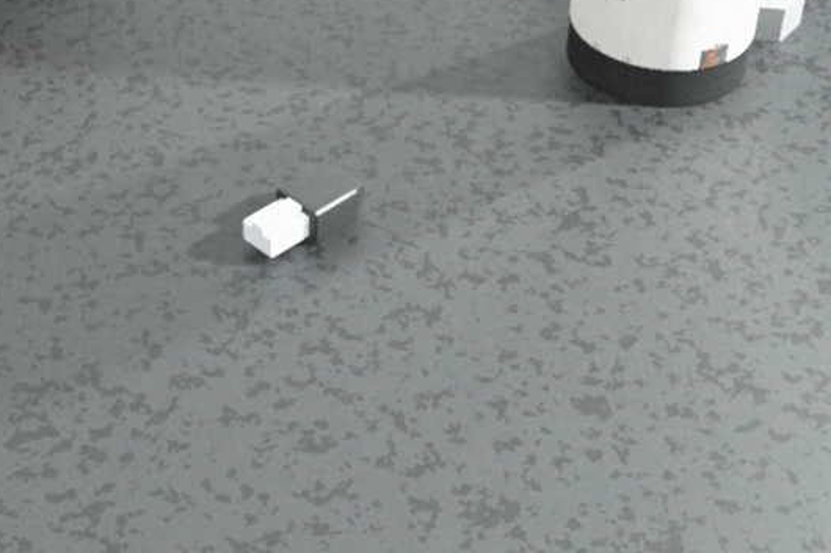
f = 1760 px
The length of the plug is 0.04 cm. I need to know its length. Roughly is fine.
That 0.04 cm doesn't fit this picture. I'd estimate 0.04 m.

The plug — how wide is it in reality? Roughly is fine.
0.02 m

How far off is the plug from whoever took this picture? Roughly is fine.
0.51 m

